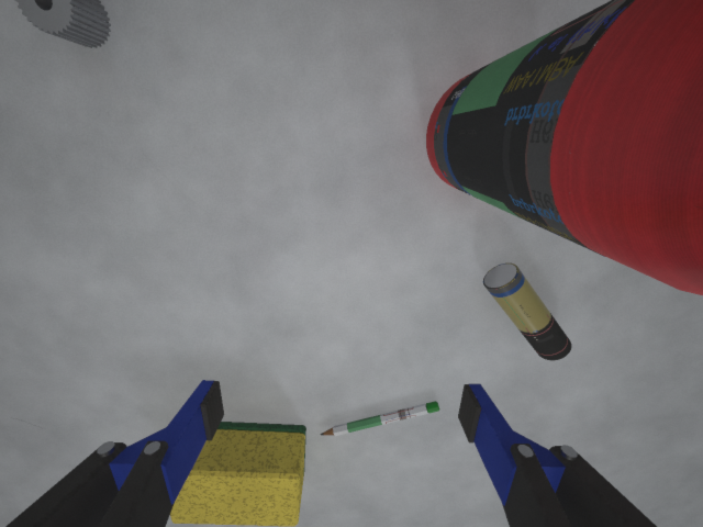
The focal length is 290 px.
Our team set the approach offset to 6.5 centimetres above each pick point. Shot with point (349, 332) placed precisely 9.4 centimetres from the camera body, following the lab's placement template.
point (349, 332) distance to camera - 9.4 centimetres.
